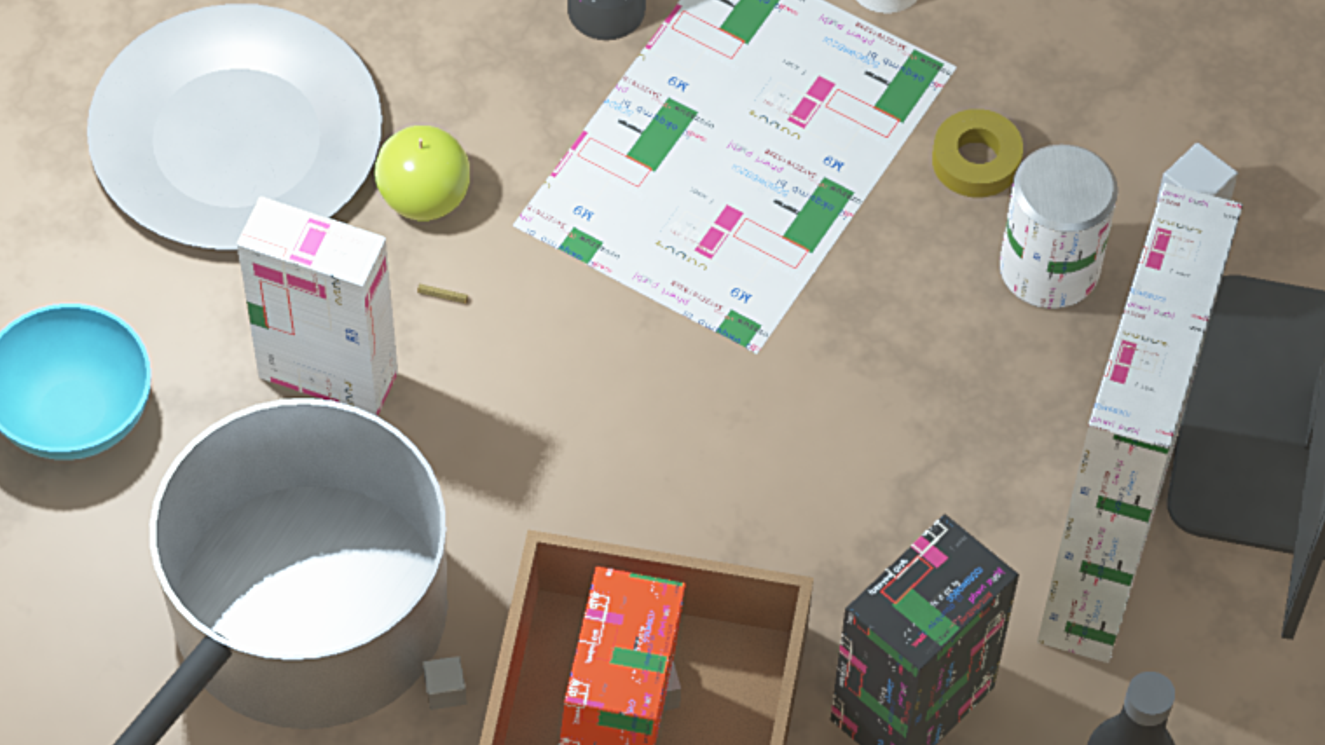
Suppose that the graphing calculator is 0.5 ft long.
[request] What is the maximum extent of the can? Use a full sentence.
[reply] The span of the can along its longest direction is 0.4 ft.
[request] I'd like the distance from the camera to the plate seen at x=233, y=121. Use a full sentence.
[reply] Along the camera's viewing axis, the plate seen at x=233, y=121 is 9.1 ft out.
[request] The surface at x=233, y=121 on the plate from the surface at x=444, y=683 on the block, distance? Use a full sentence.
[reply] Measured point to point, the surface at x=233, y=121 on the plate and the surface at x=444, y=683 on the block are 1.7 ft apart.
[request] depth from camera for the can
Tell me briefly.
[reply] The can sits 8.6 ft from the camera.
